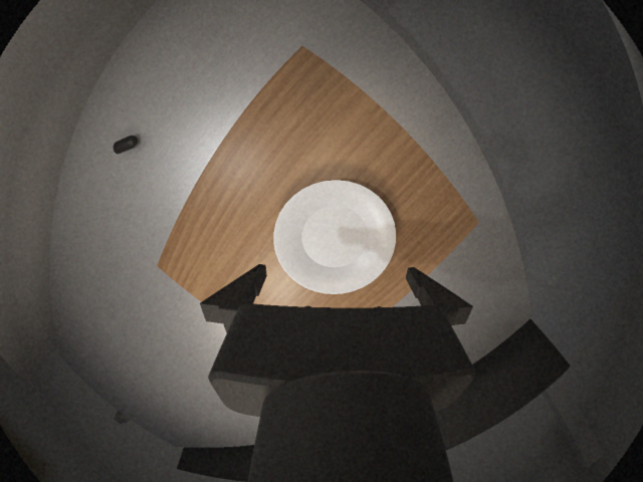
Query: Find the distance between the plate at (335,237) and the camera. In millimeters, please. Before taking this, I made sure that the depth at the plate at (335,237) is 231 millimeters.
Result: 231 millimeters
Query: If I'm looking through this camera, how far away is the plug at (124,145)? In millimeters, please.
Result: 177 millimeters
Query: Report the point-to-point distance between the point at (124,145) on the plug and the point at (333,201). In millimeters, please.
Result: 248 millimeters
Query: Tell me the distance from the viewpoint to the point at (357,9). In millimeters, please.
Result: 143 millimeters
